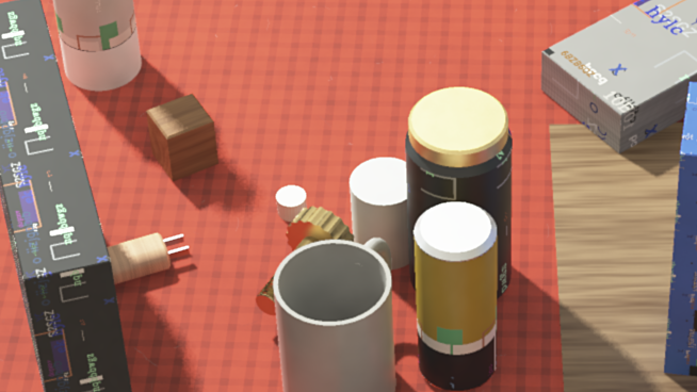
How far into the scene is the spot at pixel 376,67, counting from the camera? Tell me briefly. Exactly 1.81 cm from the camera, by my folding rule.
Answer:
I think there's been a mix-up: it looks like 1.81 m, not 1.81 cm.
